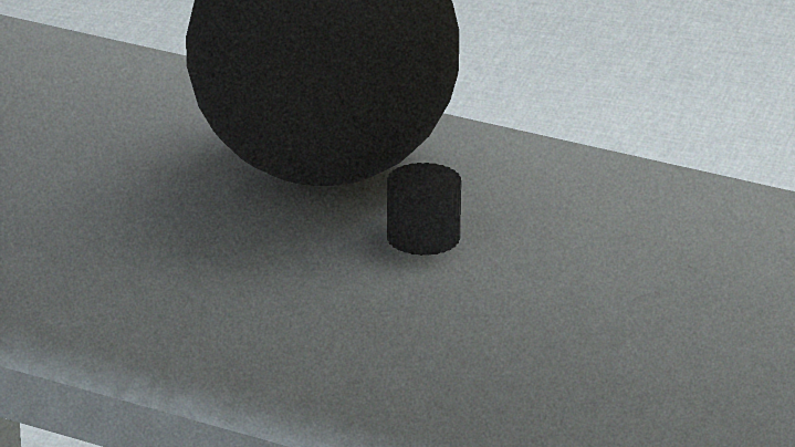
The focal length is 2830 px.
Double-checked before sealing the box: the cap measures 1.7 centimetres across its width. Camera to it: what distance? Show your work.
Actual size = 1.7 cm, as given
Edge pixels: (387, 209), (460, 209)
Apparent size = 460 - 387 = 73 px
Depth = focal length * actual size / apparent size = 2830 * 1.7 / 73 = 65.9 cm
